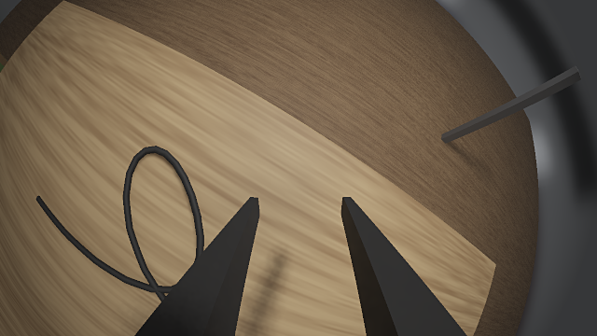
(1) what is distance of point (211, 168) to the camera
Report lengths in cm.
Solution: 14.1
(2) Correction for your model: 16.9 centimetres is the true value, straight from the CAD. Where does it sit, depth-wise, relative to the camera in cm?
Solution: 16.9
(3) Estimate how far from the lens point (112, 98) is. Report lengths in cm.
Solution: 15.2
